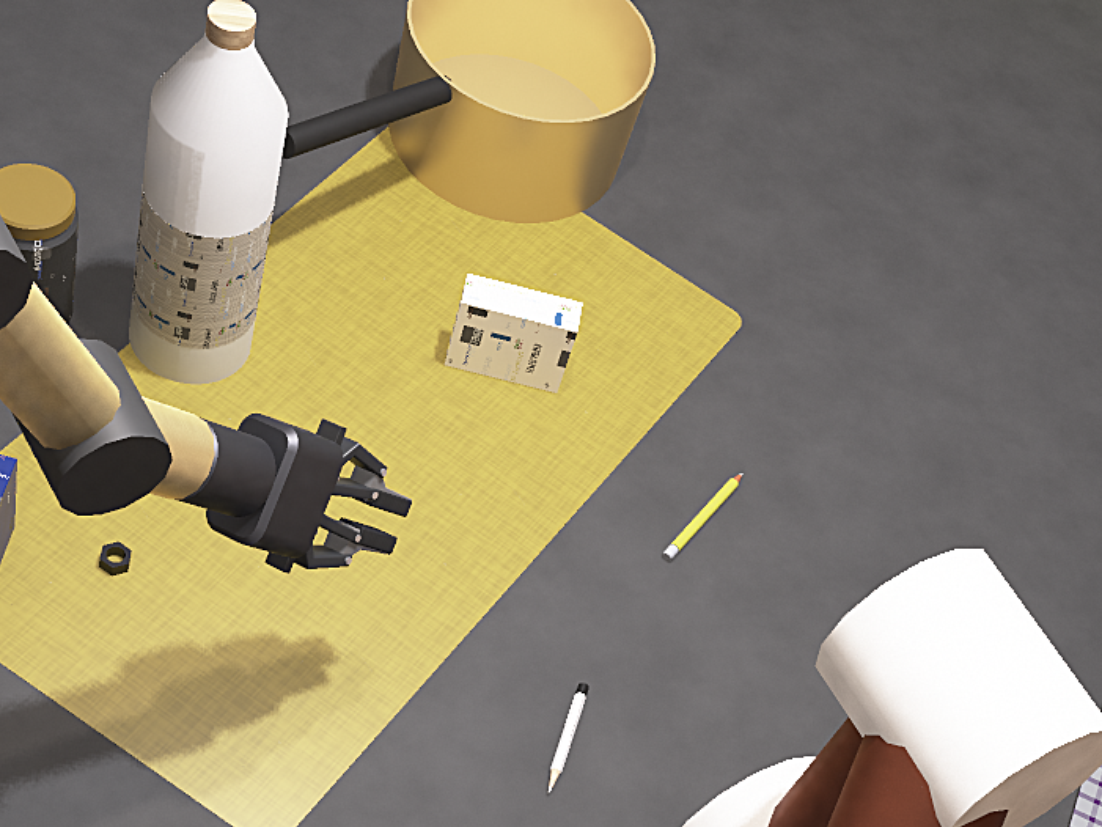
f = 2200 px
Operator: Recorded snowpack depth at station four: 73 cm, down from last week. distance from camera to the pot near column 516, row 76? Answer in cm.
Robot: 187
